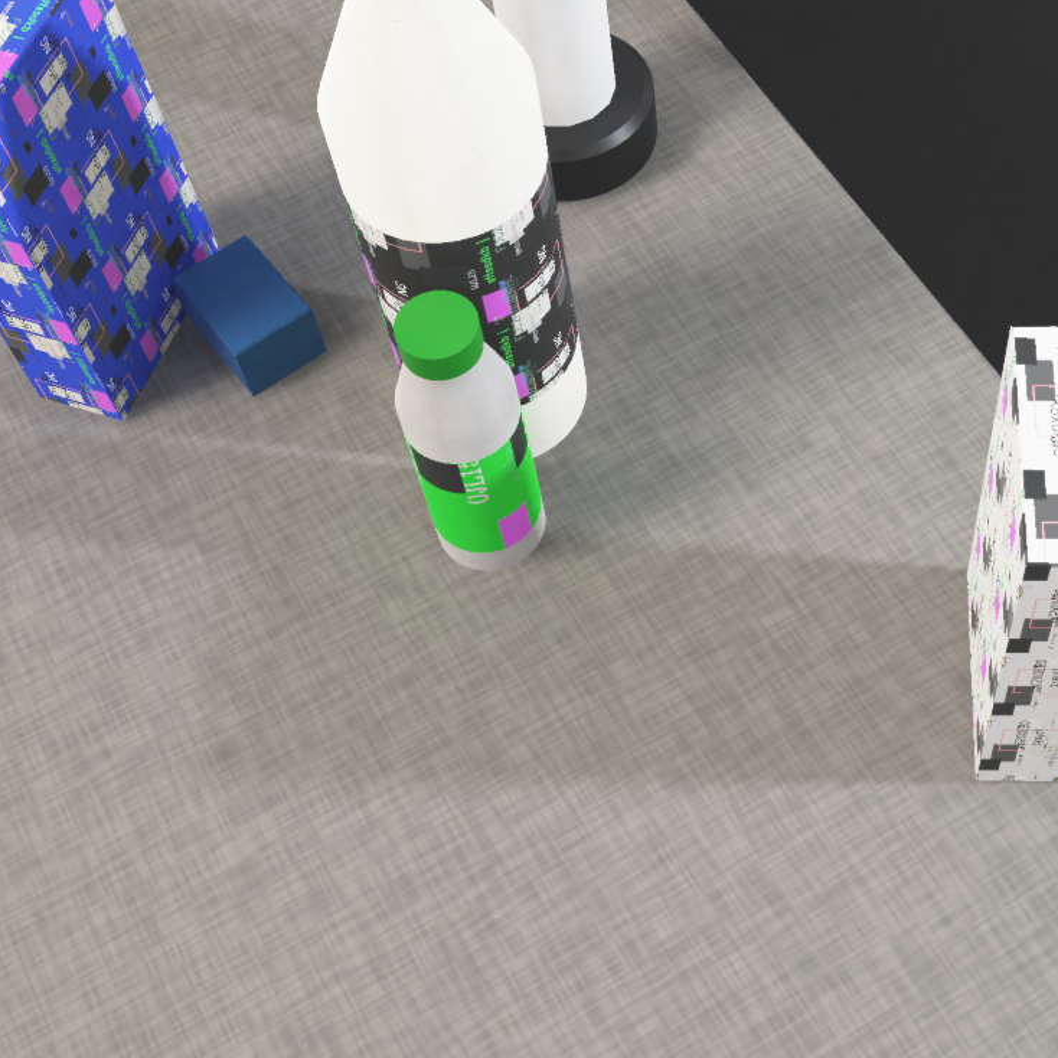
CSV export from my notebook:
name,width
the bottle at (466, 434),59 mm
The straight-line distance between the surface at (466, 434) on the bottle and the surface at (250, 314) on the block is 226 mm.
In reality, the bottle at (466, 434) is 59 mm wide.
